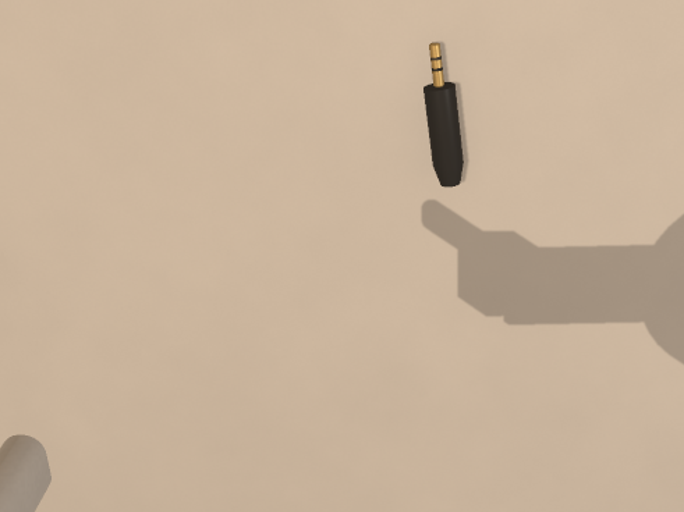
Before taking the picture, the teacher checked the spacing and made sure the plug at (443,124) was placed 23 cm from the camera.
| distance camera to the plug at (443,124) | 23 cm. |
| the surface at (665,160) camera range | 24 cm. |
